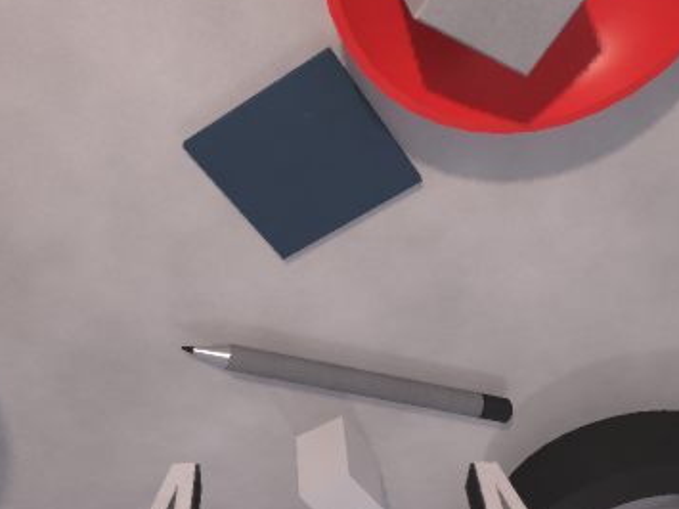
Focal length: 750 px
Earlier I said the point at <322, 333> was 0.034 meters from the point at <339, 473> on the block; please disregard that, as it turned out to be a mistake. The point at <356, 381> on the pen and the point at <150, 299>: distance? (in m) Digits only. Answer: 0.079
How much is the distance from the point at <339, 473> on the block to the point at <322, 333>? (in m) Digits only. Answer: 0.052
